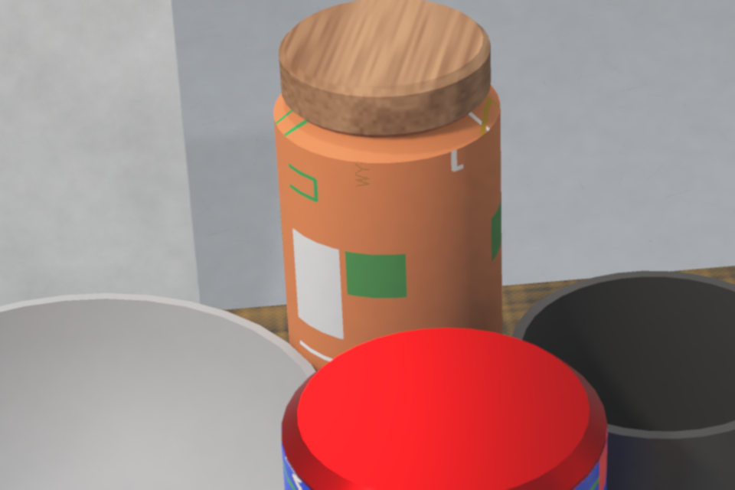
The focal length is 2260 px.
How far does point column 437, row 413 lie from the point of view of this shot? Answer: 20.1 in or so.
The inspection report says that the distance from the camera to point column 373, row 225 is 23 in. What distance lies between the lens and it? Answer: It's 23 in away.
